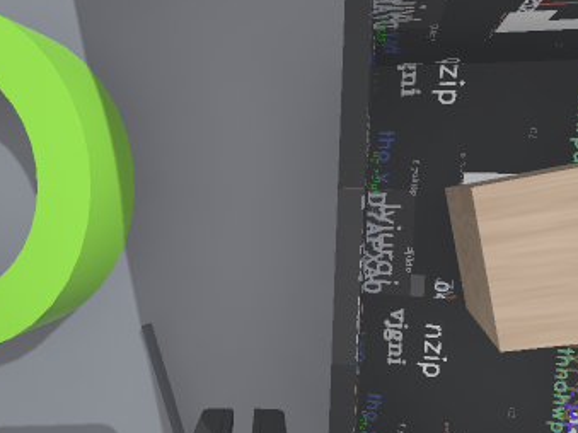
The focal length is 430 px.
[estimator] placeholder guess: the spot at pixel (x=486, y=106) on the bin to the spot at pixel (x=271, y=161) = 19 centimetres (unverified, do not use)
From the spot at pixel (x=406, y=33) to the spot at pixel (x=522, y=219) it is 4.9 centimetres.
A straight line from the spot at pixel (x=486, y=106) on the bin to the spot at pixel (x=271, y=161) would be 6.5 centimetres long.
